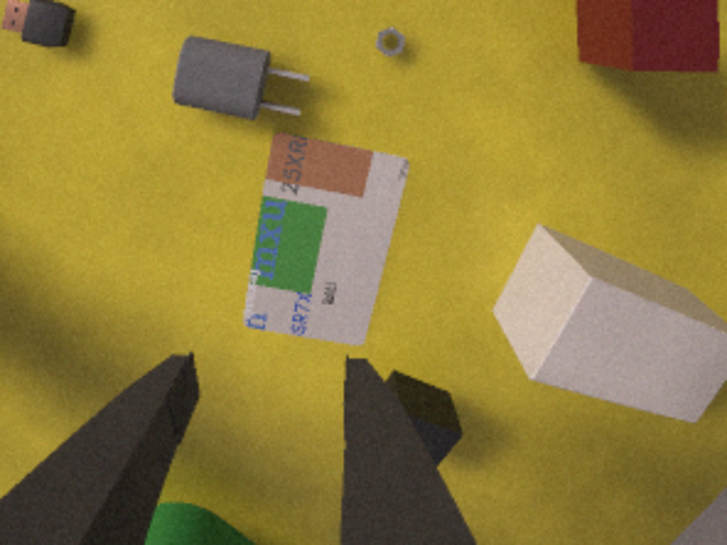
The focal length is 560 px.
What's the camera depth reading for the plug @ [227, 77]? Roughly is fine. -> 18 cm
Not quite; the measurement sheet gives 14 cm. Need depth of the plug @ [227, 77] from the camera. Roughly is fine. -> 14 cm
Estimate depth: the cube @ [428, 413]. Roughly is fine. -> 18 cm
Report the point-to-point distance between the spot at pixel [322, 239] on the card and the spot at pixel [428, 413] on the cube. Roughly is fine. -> 7 cm
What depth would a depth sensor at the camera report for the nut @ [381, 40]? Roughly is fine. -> 15 cm
